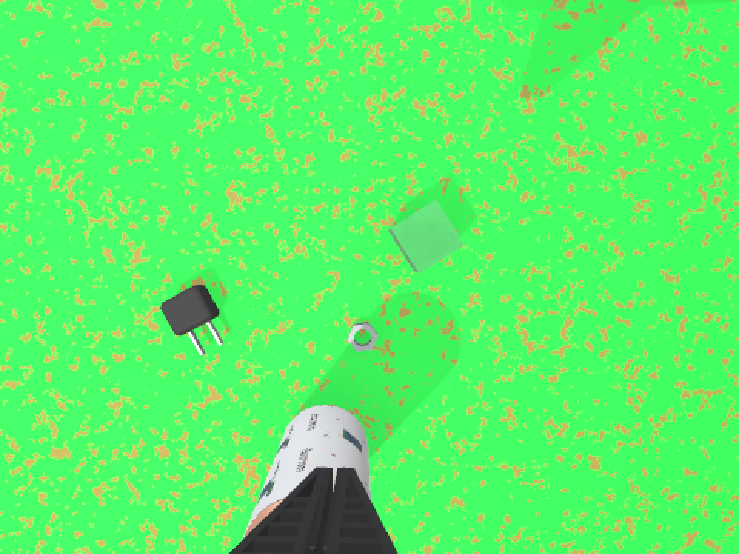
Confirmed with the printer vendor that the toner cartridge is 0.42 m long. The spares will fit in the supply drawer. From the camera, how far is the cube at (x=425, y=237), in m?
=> 0.312 m
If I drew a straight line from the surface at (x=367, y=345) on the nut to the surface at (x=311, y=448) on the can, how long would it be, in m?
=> 0.085 m
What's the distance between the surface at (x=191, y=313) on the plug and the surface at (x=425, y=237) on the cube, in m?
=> 0.141 m
